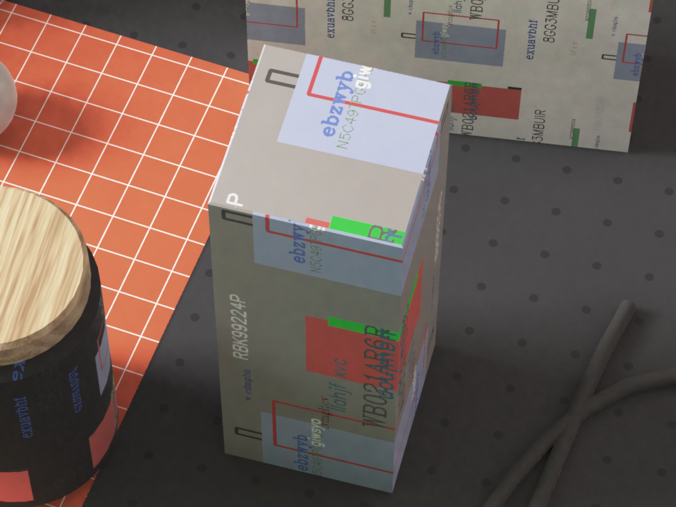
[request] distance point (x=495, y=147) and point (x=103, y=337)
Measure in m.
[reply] approx. 0.238m
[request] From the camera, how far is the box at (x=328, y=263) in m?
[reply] approx. 0.971m
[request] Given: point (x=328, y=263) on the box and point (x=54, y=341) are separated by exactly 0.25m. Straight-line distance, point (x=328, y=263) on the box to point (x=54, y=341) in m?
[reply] 0.25m
